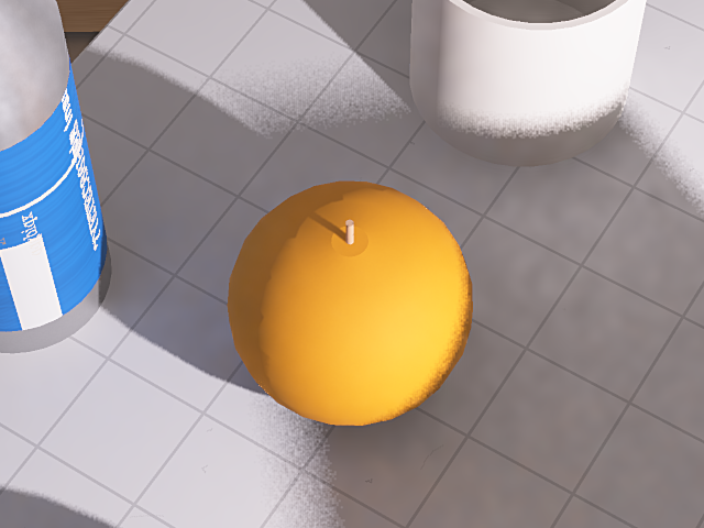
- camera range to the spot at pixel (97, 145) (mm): 694
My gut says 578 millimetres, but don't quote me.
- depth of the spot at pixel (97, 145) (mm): 694
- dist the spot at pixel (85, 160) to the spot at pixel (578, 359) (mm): 183
